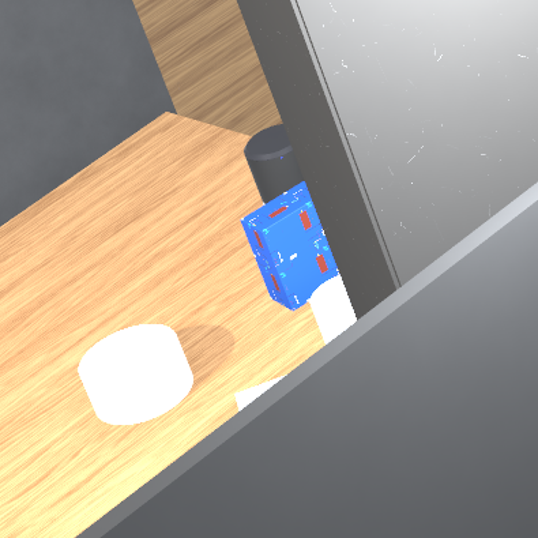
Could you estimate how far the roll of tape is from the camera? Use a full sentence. The scene depth at the roll of tape is 3.26 meters.
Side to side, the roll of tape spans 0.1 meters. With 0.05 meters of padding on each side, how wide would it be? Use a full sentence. Going by the figure you gave, it's 0.2 meters.
